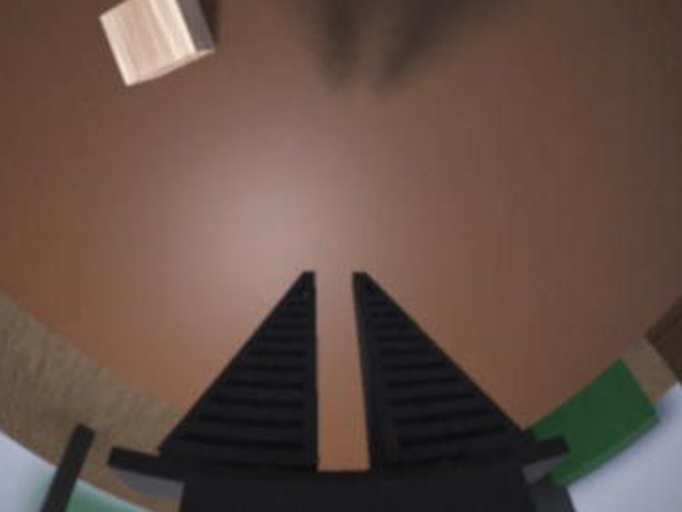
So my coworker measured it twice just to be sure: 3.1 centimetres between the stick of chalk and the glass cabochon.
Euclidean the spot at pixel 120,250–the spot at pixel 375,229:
19 centimetres
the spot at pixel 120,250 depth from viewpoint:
23.9 centimetres
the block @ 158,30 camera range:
13 centimetres
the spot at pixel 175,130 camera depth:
19.6 centimetres
